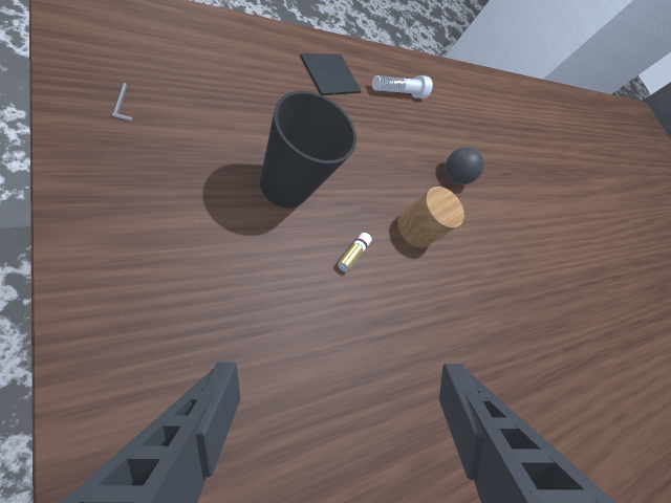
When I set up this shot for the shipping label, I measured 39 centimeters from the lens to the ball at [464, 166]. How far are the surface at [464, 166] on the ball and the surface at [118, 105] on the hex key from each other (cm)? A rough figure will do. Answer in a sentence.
The distance from the surface at [464, 166] on the ball to the surface at [118, 105] on the hex key is 33 centimeters.
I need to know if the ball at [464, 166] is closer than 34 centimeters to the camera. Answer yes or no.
no
